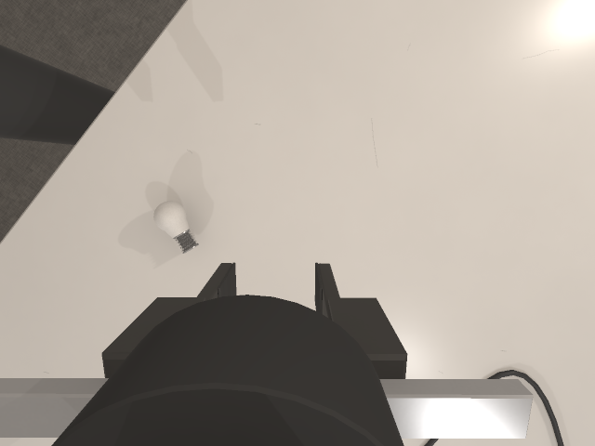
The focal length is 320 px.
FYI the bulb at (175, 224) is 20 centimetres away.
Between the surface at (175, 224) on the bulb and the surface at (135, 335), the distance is 13.7 centimetres.
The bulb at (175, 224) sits 20 centimetres from the camera.
